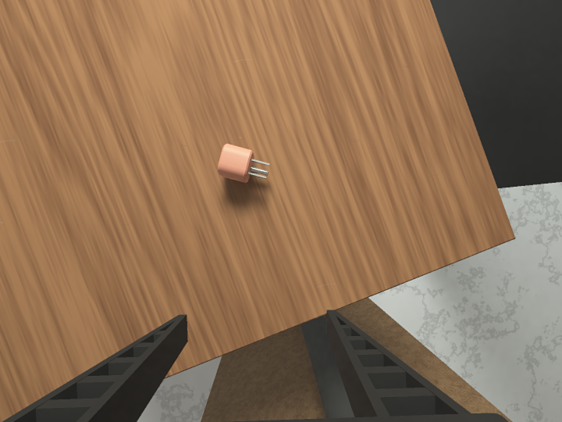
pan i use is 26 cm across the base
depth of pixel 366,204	26.4 cm.
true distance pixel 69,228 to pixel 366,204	30.3 cm.
